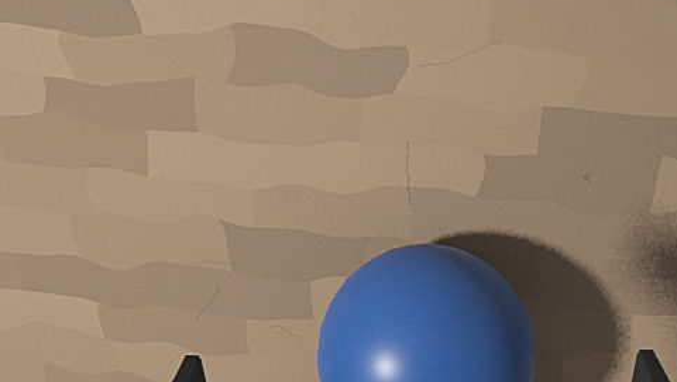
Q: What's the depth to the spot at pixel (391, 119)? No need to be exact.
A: 0.23 m
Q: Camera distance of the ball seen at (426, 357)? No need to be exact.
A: 0.18 m
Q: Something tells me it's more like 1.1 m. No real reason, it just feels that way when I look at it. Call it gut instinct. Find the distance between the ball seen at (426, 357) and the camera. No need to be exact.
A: 0.18 m
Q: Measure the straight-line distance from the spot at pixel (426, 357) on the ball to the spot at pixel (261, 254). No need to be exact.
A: 0.09 m
